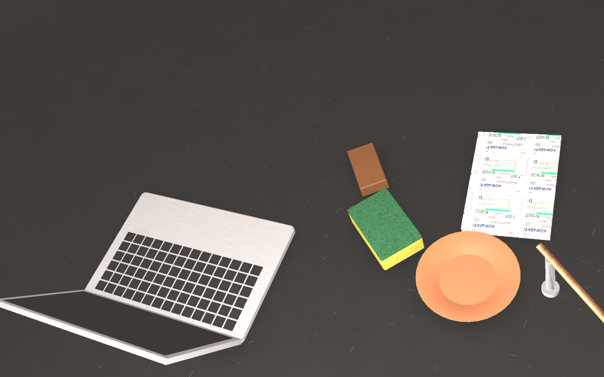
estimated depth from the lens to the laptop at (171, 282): 120.1 cm.
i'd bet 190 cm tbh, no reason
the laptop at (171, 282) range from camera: 120.1 cm.
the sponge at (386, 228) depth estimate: 112.6 cm.
